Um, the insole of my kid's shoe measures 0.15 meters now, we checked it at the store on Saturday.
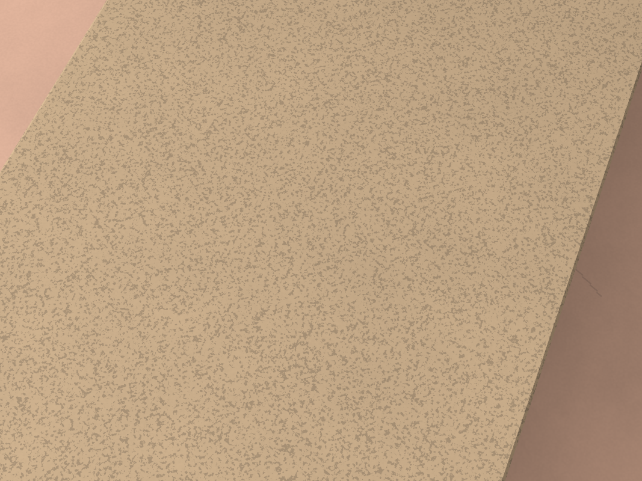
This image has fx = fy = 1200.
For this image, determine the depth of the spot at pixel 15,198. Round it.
About 0.32 meters.

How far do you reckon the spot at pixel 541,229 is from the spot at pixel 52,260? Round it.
~0.13 meters

